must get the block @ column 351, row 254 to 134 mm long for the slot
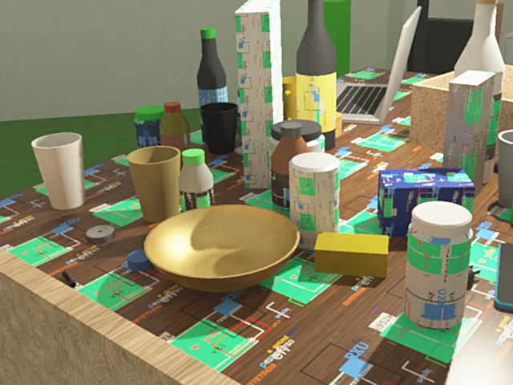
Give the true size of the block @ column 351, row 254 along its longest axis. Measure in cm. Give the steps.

Depth ≈ 72.2 cm
Edge pixels: (314, 252), (387, 256)
Size in pixels = √((387 − 314)² + (256 − 252)²) = 73 px
Focal length ≈ 590 px
Physical size = depth × size in pixels ÷ focal length = 72.2 × 73 ÷ 590 = 8.9 cm
